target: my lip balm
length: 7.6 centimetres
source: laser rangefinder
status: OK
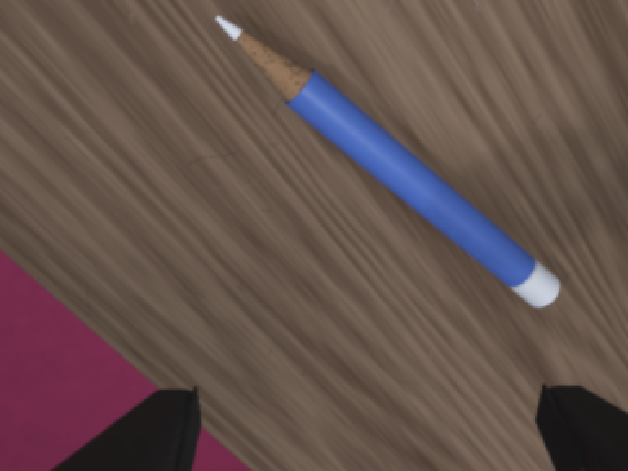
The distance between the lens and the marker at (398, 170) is 19.3 centimetres.
